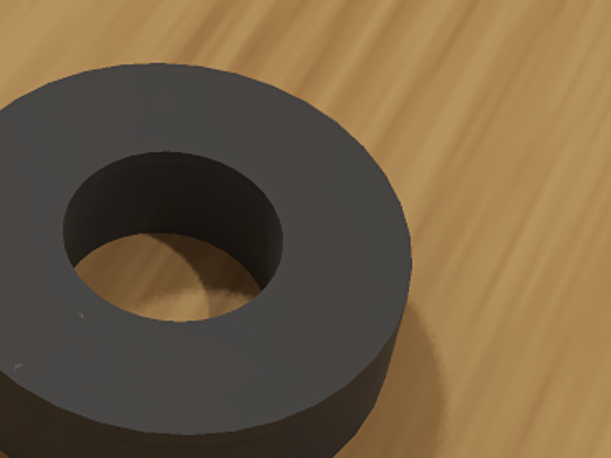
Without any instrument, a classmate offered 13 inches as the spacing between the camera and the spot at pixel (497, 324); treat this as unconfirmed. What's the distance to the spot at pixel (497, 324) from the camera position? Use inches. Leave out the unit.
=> 11.7
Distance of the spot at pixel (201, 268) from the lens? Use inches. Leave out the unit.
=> 11.7
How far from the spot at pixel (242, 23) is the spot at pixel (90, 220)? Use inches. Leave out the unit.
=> 2.4
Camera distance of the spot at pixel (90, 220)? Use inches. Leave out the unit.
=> 11.4
